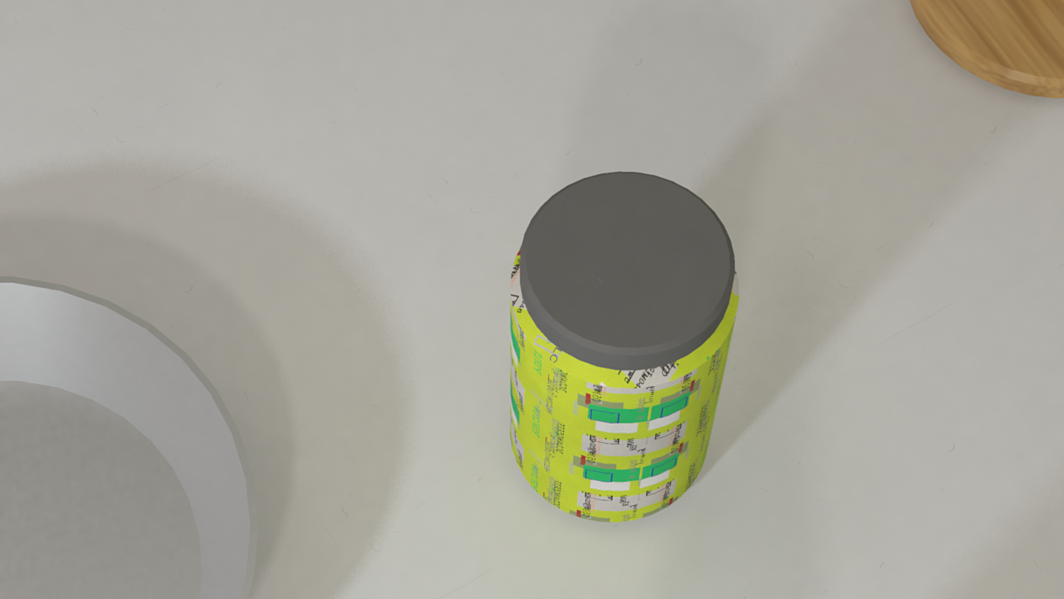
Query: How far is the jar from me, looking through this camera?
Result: 64.3 centimetres
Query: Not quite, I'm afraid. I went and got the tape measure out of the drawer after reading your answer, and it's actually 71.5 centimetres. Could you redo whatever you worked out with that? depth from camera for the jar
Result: 71.5 centimetres
